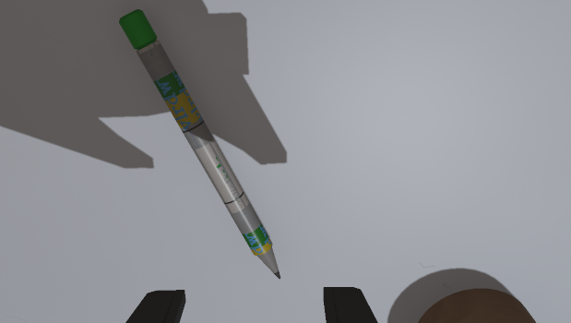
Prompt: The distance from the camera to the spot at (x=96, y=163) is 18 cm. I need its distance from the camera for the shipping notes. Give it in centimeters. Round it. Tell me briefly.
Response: The spot at (x=96, y=163) has a depth from the camera of 18 cm.

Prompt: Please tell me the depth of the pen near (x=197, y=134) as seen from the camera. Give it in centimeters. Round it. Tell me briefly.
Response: The distance from the camera to the pen near (x=197, y=134) is 17 cm.

